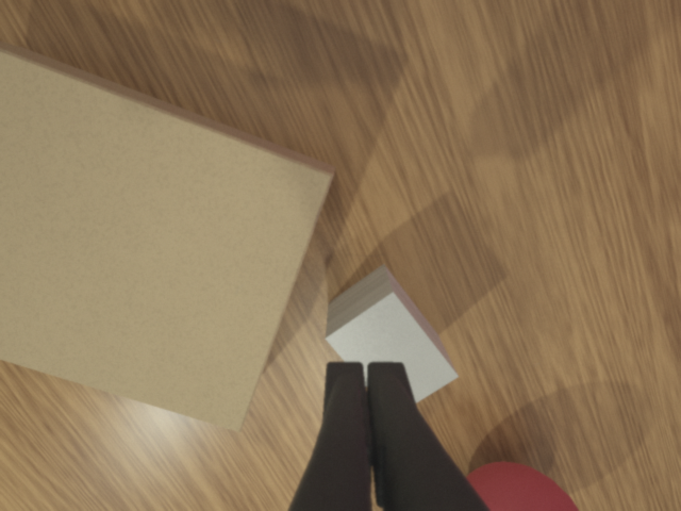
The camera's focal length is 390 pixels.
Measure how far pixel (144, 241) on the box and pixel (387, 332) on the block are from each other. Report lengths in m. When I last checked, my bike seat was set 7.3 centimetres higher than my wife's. 0.086 m
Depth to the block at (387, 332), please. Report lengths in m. 0.139 m
